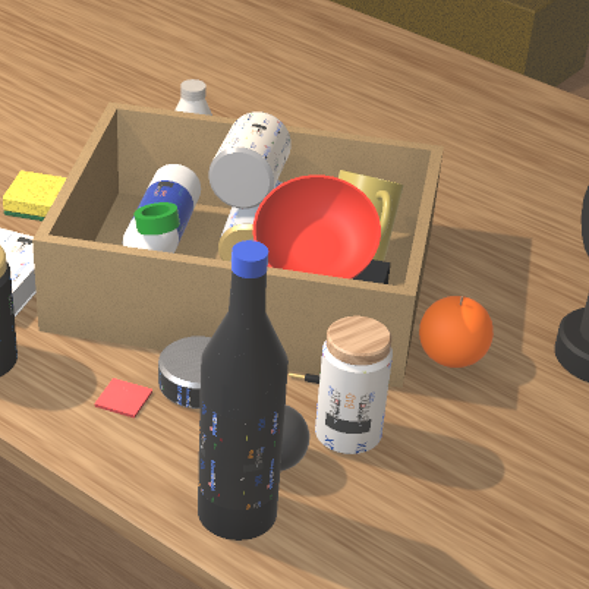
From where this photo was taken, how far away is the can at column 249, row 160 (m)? I'd say 1.58 m.
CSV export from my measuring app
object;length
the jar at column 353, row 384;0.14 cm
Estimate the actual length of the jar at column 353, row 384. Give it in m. Roughly 0.14 m. The 0.14 cm figure must have the wrong number or unit.
